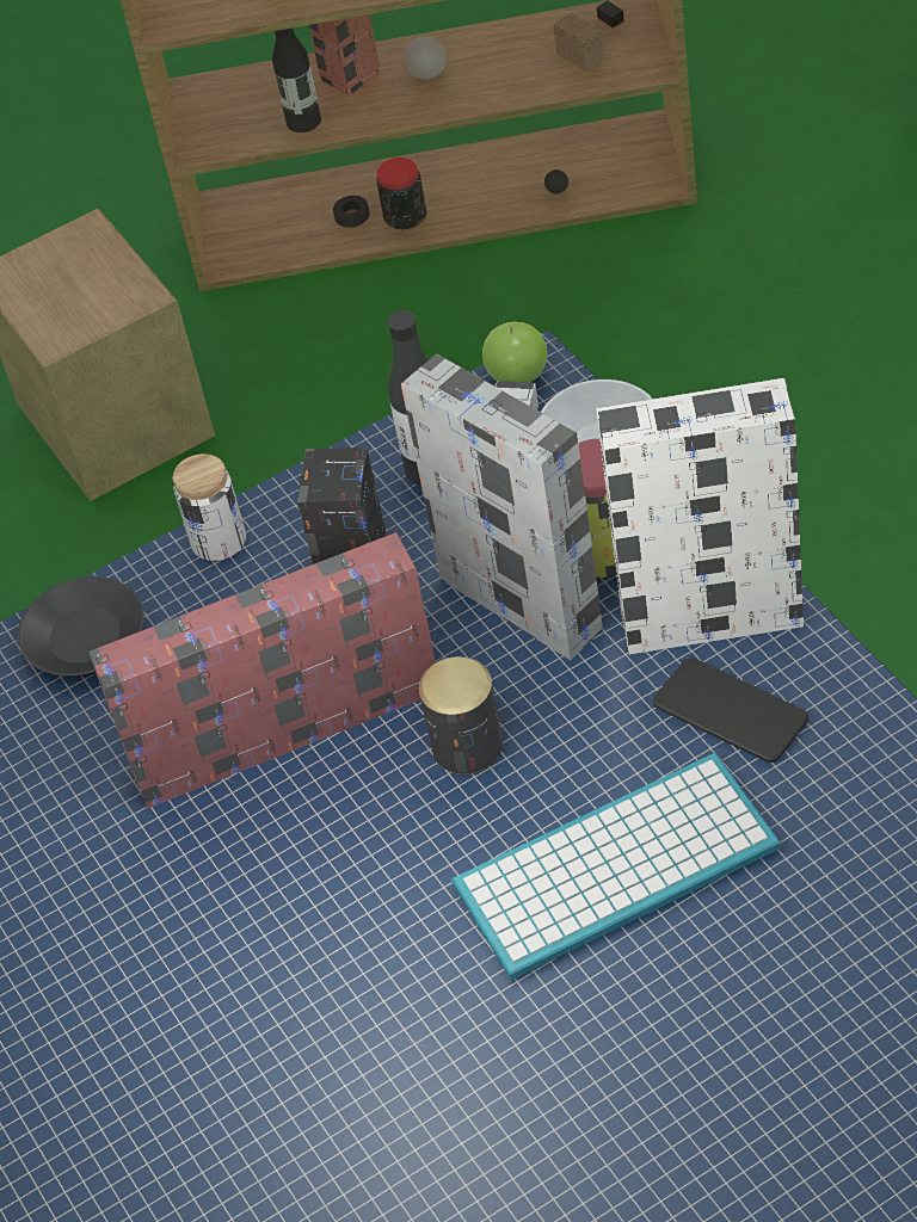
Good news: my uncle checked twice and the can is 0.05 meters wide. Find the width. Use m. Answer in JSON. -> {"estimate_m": 0.05}
